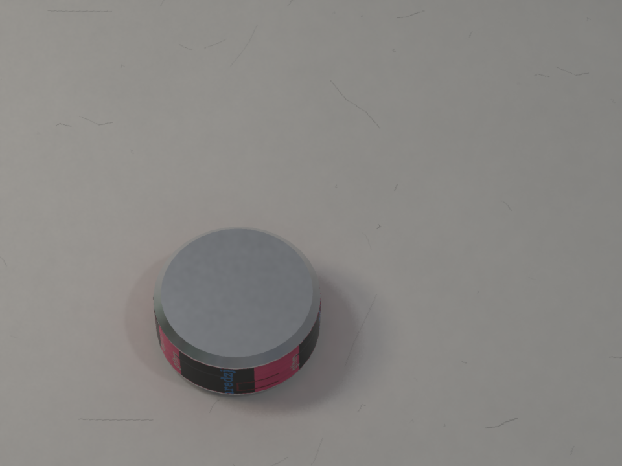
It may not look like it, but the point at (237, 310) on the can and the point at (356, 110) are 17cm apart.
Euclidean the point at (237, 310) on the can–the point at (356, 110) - 17cm
